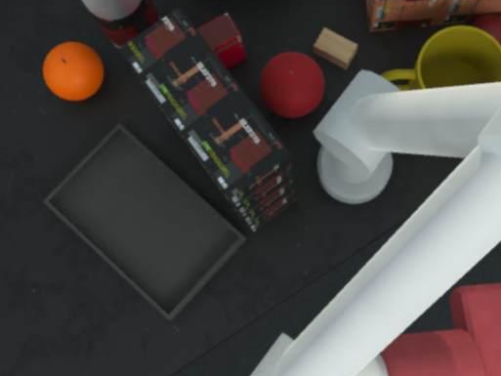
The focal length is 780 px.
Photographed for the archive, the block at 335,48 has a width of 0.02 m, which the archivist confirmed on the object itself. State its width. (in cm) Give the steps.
True size: about 2.0 cm (given)
There's nothing to calculate: the width is 2.0 cm.
